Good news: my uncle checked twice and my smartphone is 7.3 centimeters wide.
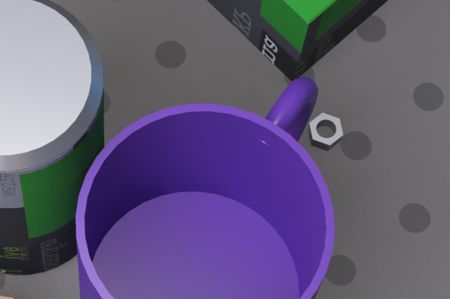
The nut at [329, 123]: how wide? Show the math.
Depth ≈ 63.5 cm
Edge pixels: (308, 125), (342, 137)
Apparent span = √((342 - 308)² + (137 - 125)²) = 36 px
Focal length ≈ 1550 px
Actual span = depth · apparent span / focal length = 63.5 · 36 / 1550 = 1.5 cm
